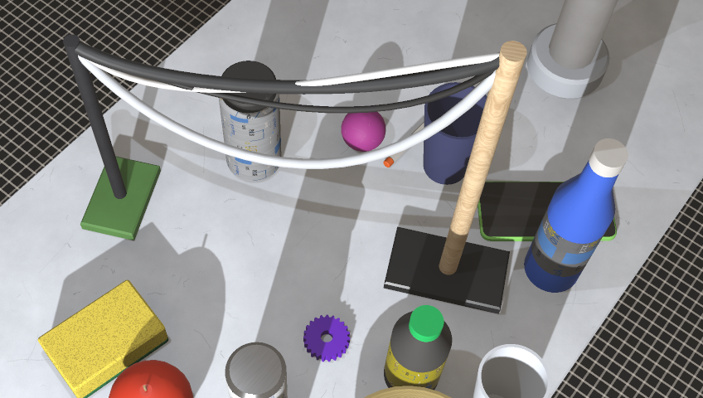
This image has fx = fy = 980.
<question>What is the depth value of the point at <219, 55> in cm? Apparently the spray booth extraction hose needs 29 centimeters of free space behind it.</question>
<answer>around 117.1 cm</answer>
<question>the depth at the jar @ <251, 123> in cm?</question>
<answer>around 98.2 cm</answer>
